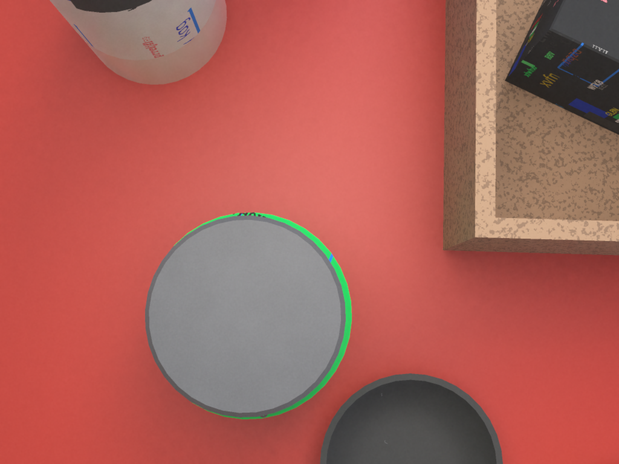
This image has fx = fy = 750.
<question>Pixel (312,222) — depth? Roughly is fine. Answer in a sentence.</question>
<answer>That's 39 cm.</answer>
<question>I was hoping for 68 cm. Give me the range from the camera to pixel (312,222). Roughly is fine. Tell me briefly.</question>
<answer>Estimated at 39 cm.</answer>
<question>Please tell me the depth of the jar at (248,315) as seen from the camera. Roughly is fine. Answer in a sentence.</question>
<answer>I'd estimate 29 cm.</answer>
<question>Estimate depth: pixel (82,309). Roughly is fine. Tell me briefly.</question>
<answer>Somewhere near 38 cm.</answer>
